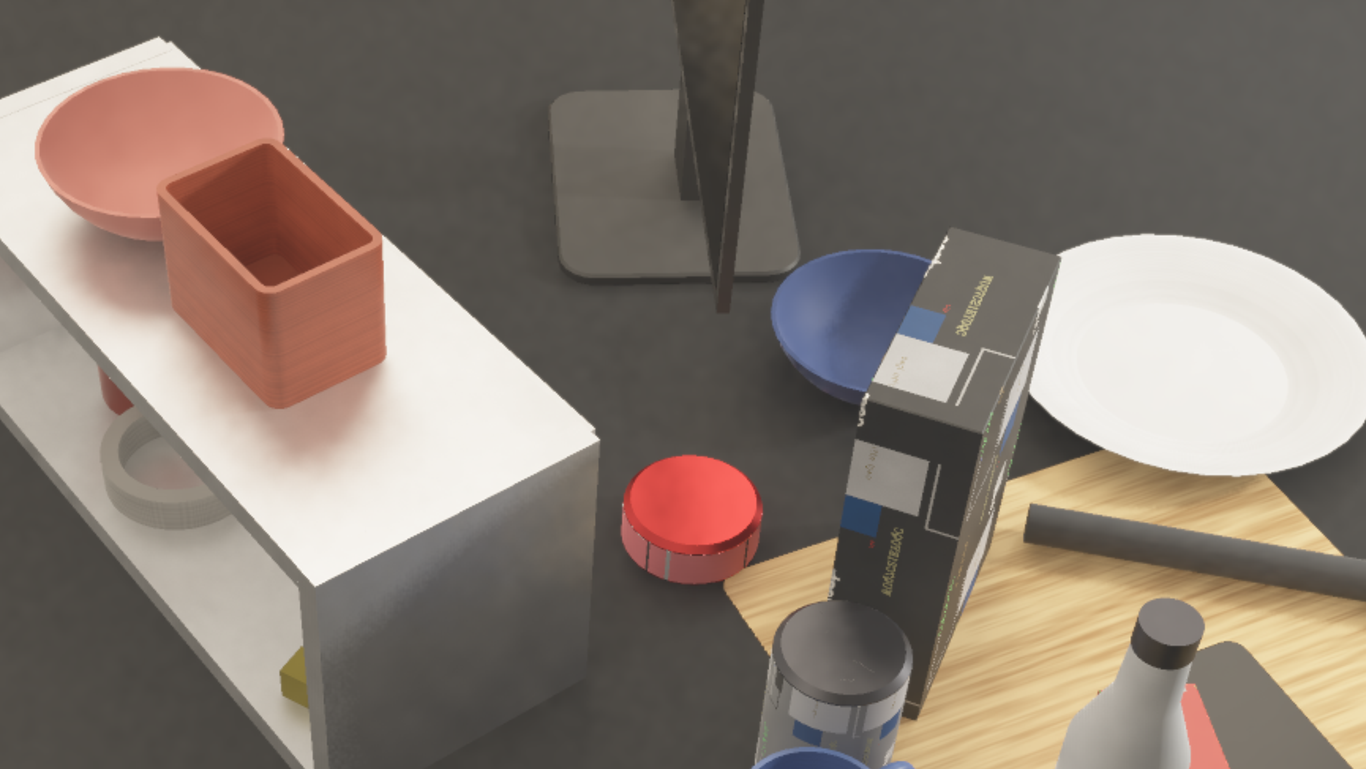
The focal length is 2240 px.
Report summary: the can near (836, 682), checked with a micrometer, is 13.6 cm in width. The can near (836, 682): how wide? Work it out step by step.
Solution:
Physical size = 13.6 cm (from the question)
There's nothing to calculate: the width is 13.6 cm.
